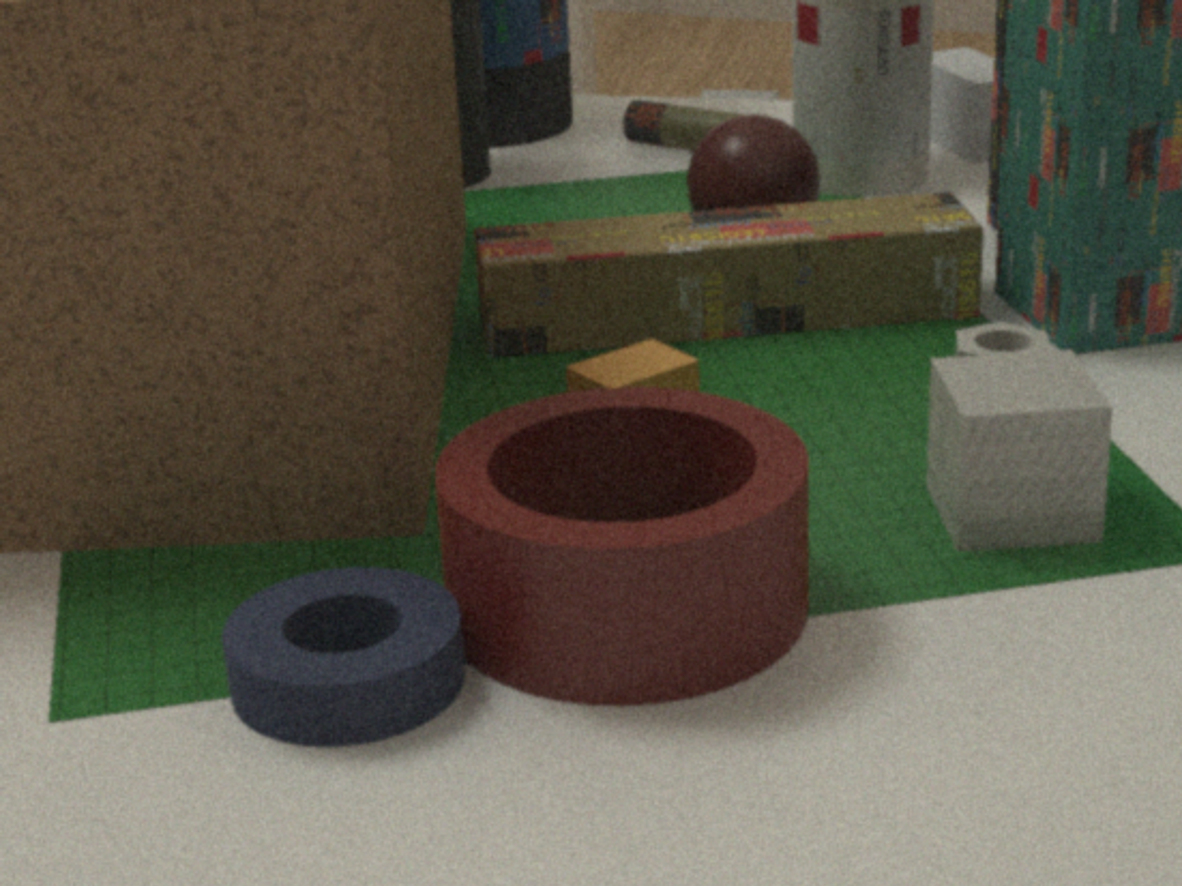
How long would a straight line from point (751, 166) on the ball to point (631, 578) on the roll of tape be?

Roughly 13.5 inches.

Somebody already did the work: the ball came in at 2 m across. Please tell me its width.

That 2 m doesn't fit this picture. I'd estimate 2 inches.

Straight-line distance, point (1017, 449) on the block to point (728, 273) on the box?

Roughly 7.6 inches.

